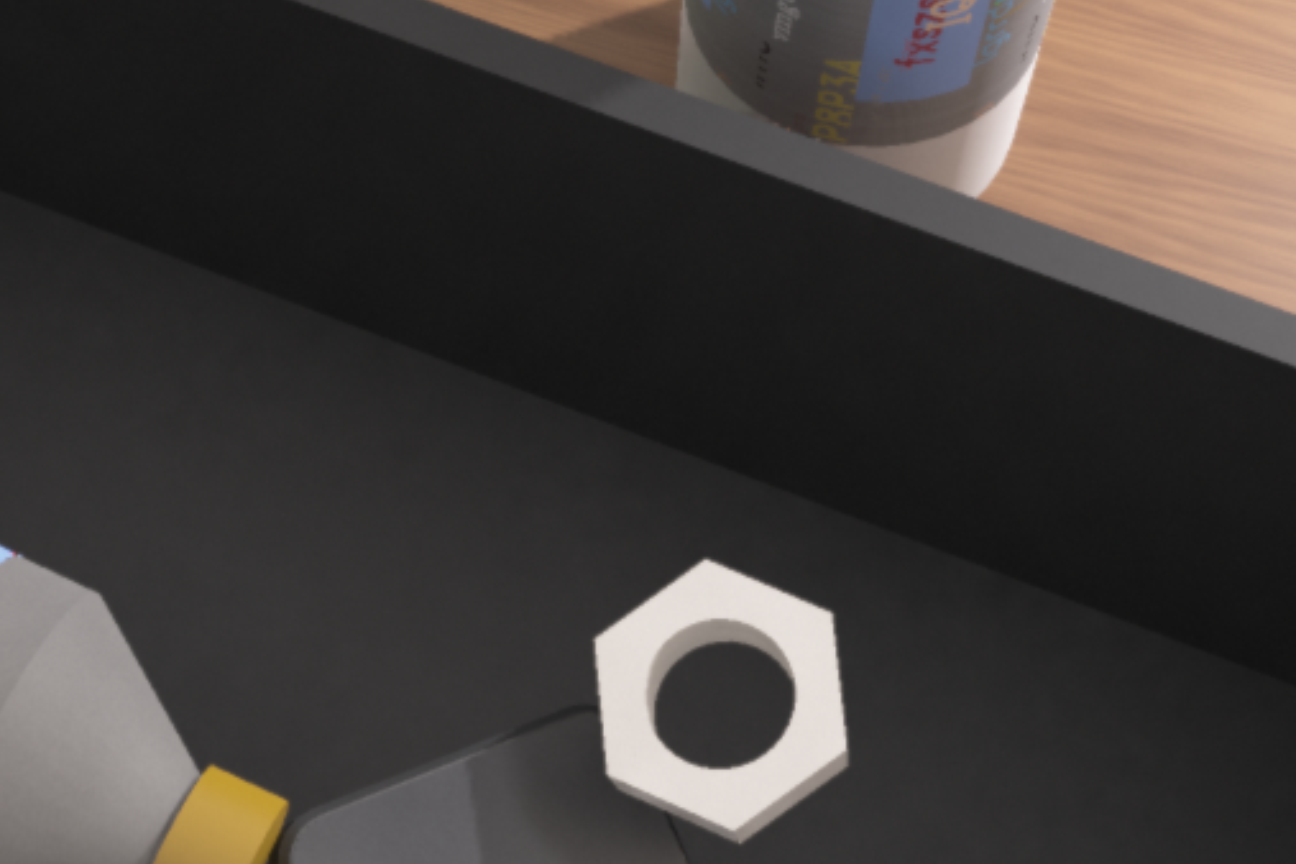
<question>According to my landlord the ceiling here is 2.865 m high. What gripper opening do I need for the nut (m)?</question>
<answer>0.039 m</answer>
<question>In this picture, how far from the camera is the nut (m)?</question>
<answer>0.427 m</answer>
